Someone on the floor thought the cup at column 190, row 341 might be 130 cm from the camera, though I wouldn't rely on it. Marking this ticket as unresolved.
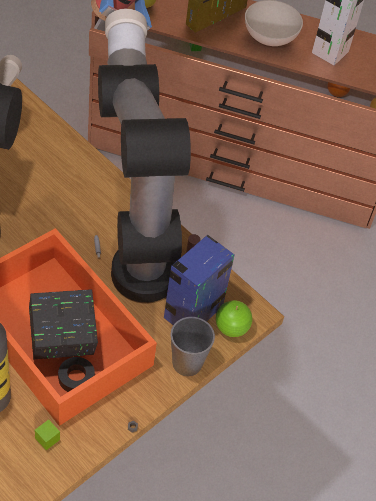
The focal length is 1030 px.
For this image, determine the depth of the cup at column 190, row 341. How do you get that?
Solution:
Actual size ~ 10.6 cm
Opposite edges: (192, 317), (192, 375)
Size in pixels = 375 - 317 = 58 px
Depth = focal length * actual size / size in pixels = 1030 * 10.6 / 58 = 188.2 cm
